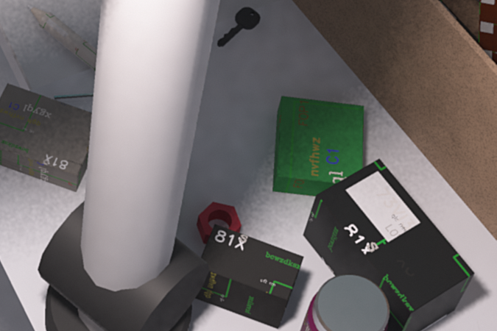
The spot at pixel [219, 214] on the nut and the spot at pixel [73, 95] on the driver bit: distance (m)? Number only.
0.17
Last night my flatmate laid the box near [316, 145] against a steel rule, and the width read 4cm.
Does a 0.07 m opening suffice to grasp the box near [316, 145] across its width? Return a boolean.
True
